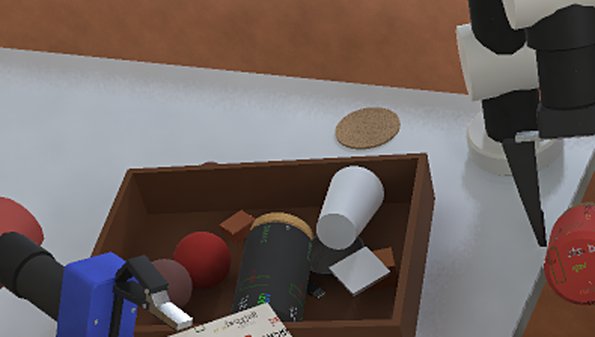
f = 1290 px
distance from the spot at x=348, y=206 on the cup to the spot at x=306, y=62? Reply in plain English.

Roughly 0.59 meters in a straight line.

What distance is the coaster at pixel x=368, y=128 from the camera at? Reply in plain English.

Looks like 1.8 meters.

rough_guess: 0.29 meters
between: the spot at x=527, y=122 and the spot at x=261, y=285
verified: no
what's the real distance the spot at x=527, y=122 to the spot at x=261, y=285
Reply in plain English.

The distance is about 0.42 meters.

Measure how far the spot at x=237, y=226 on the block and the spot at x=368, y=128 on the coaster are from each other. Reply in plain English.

That's roughly 0.26 meters.

